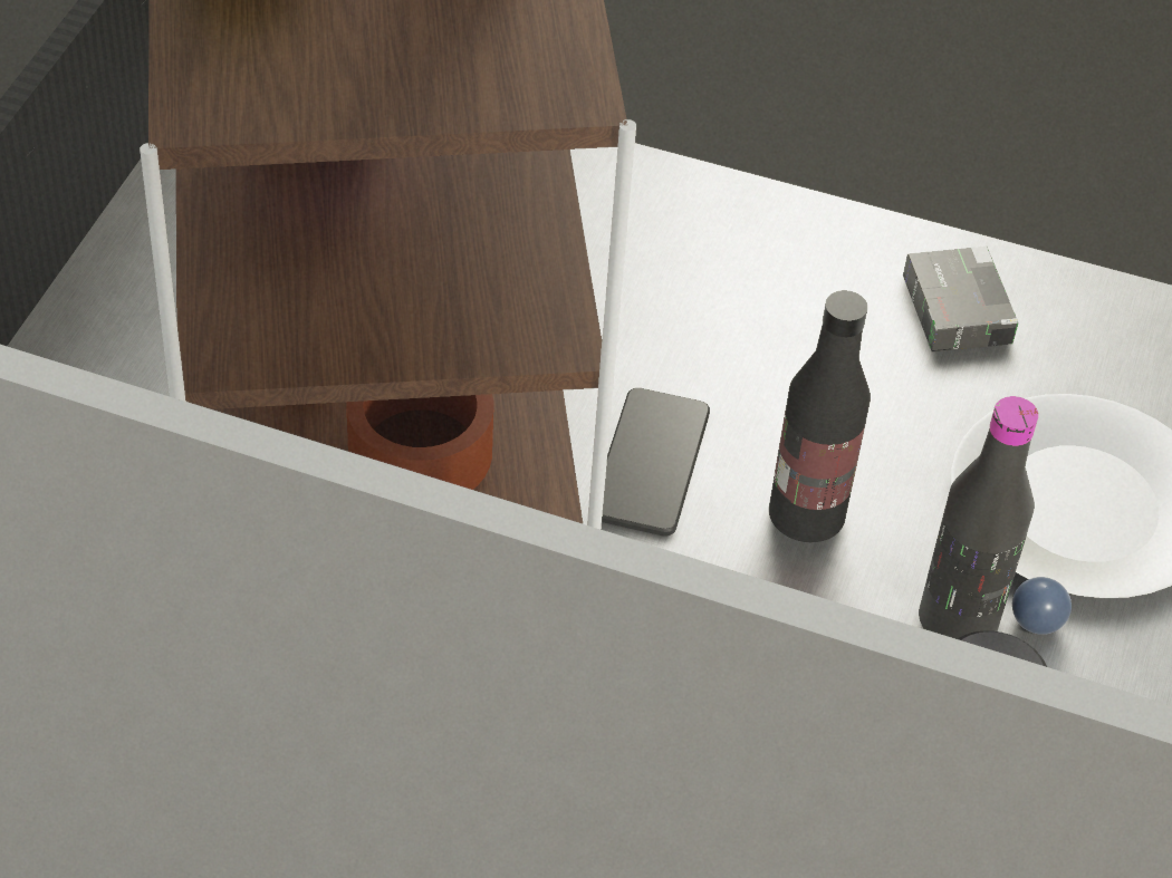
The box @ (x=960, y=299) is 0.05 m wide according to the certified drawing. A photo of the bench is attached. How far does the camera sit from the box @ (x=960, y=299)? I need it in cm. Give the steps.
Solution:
Physical size = 5.0 cm (your figure)
Opposite edges: (914, 303), (1006, 294)
Size in the image = √((1006 − 914)² + (303 − 294)²) = 92 px
Focal length ≈ 2380 px
Depth = focal length × physical size / size in the image = 2380 × 5.0 / 92 = 129.3 cm
